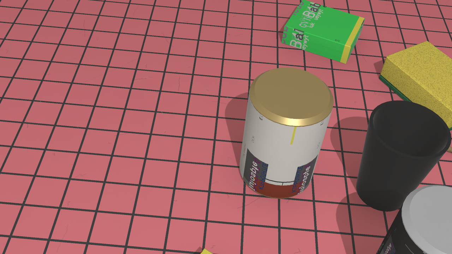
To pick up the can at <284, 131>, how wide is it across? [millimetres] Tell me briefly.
That'd be about 71 millimeters.
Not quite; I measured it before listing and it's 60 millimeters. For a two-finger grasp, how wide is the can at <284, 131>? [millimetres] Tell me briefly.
60 millimeters wide.
